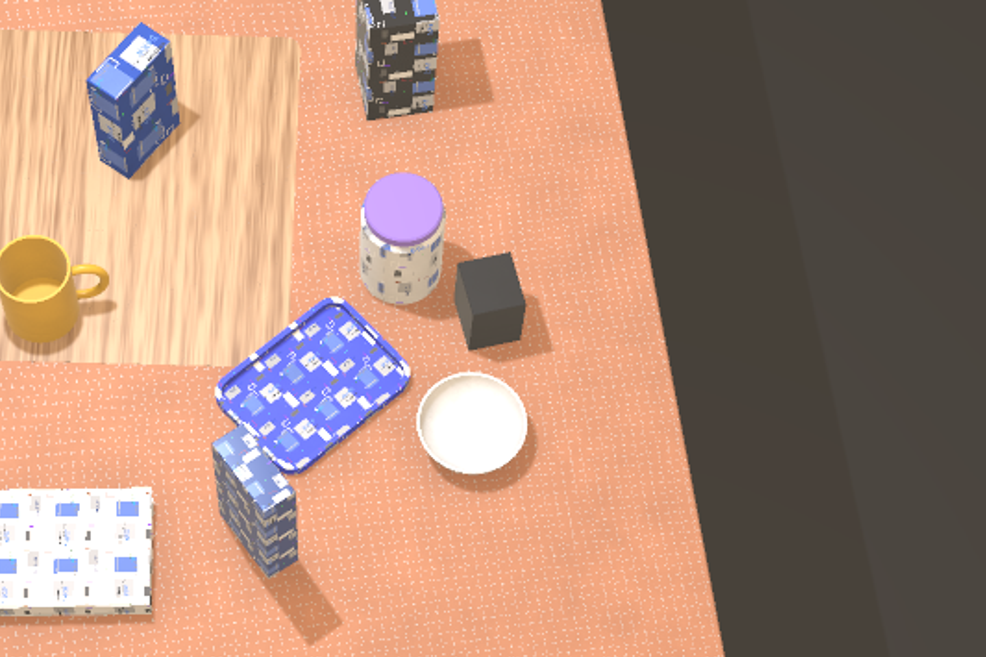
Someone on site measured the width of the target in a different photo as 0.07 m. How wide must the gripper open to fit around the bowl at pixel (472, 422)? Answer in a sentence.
The true width of the bowl at pixel (472, 422) is 0.11 m.
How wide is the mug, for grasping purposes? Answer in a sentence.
For the mug, the width is 0.1 m.
